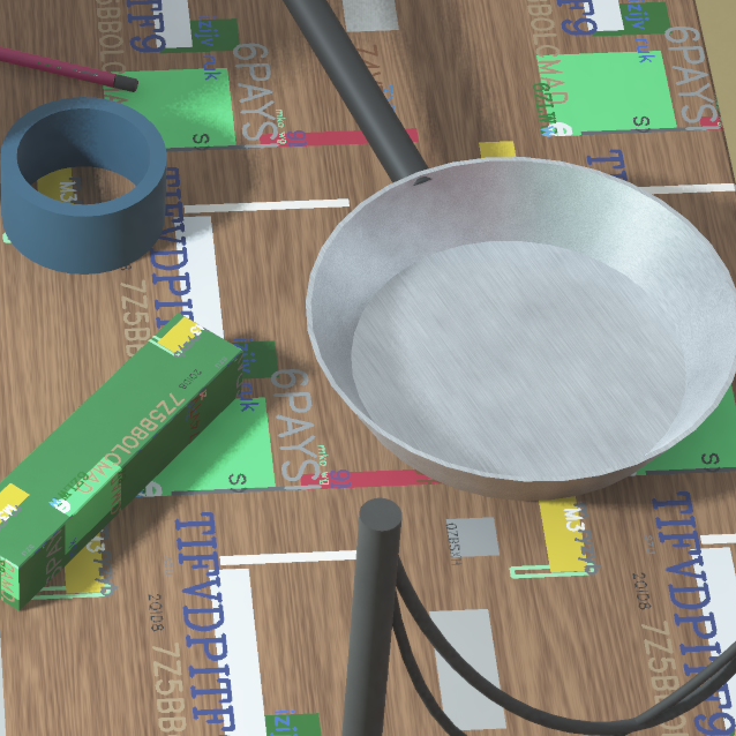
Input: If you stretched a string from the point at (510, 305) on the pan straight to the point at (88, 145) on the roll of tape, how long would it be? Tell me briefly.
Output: Estimated: 0.9 ft.
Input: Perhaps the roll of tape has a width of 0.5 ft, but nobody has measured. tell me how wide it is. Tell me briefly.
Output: 0.3 ft, roughly.
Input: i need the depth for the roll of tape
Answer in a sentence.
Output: Its depth is about 8.2 ft.
